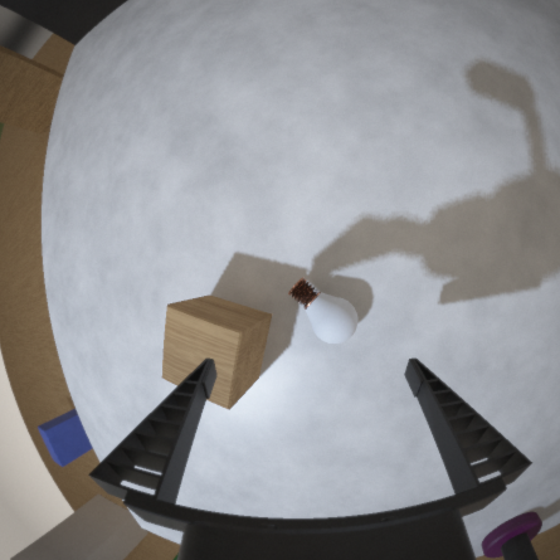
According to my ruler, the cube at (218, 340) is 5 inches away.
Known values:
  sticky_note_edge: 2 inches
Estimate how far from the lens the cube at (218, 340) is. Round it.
5 inches
